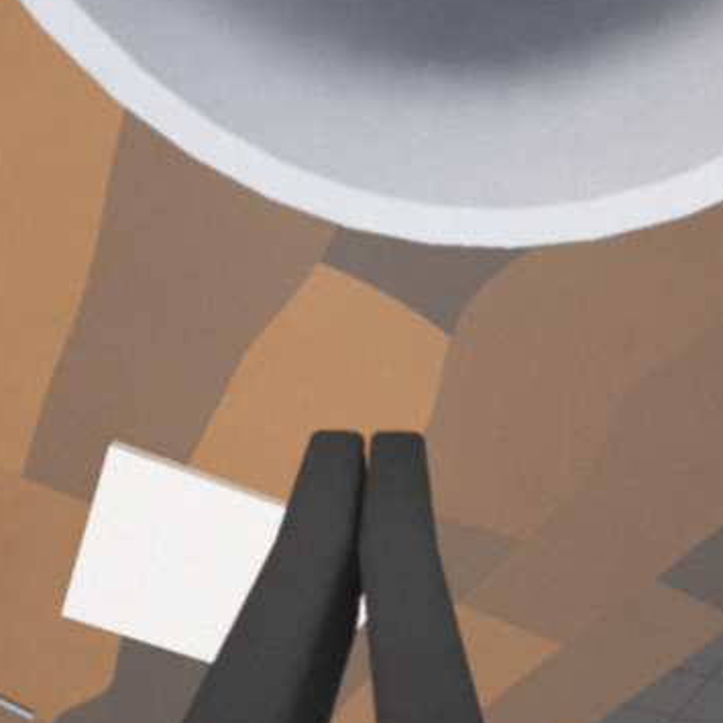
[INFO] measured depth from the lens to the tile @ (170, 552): 245 mm
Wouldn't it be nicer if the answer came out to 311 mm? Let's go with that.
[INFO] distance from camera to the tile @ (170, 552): 245 mm
